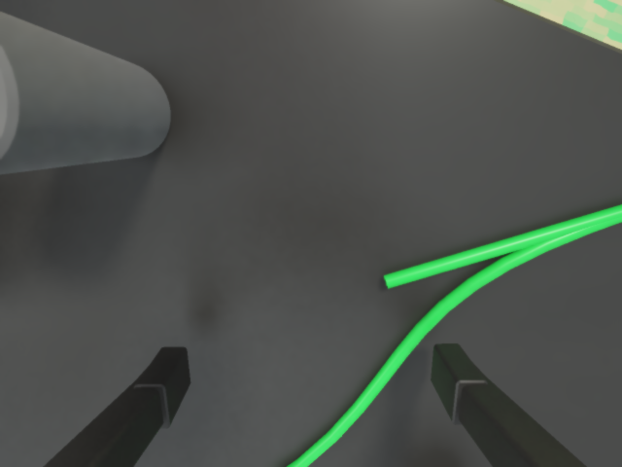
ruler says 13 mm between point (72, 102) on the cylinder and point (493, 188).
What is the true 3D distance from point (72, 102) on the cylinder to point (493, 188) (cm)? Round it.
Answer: That 13 mm doesn't fit this picture. I'd estimate 13 cm.
